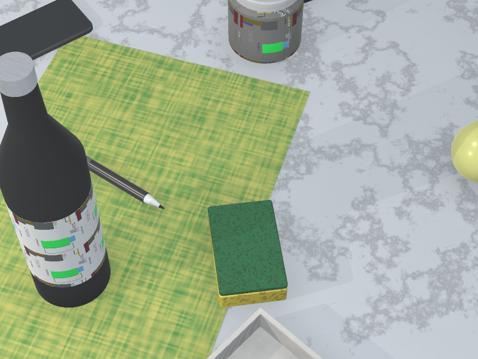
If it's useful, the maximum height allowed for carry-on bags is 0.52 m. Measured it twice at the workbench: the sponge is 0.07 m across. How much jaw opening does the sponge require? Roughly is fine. 0.07 m
